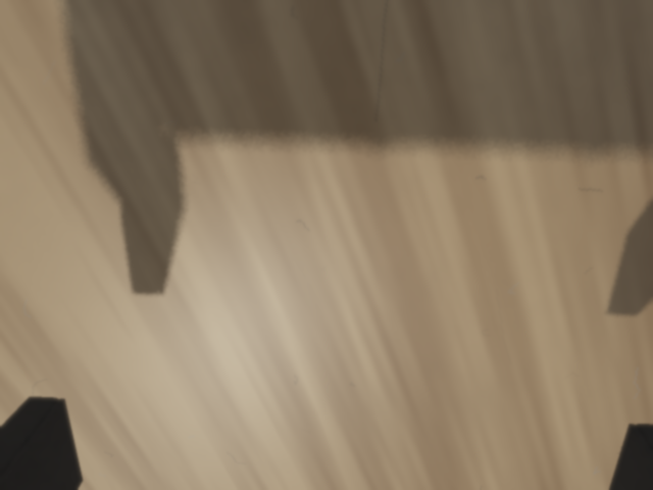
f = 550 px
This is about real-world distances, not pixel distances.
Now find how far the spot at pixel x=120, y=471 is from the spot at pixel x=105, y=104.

0.09 m

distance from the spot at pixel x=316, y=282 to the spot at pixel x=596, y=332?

0.06 m

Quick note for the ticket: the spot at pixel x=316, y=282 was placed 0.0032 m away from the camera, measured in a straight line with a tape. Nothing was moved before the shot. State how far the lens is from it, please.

About 0.11 m, going by the photo. Is 0.0032 m a typo?

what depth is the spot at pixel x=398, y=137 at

0.09 m

